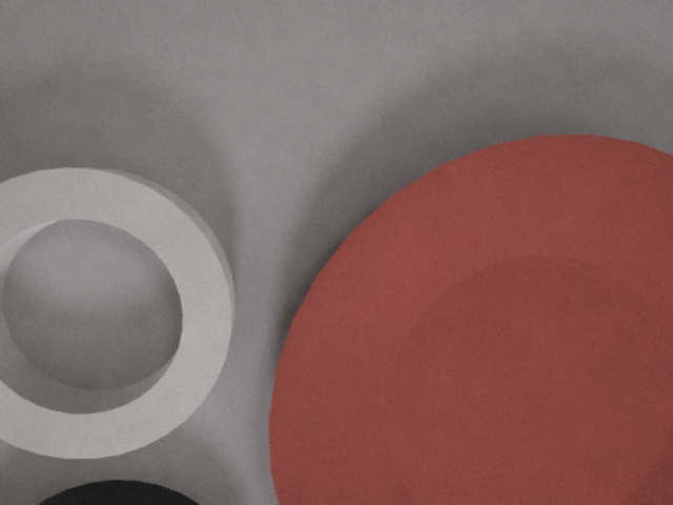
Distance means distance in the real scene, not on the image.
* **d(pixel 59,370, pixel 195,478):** 7.6 cm
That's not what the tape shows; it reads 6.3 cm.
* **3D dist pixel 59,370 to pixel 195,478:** 6.3 cm
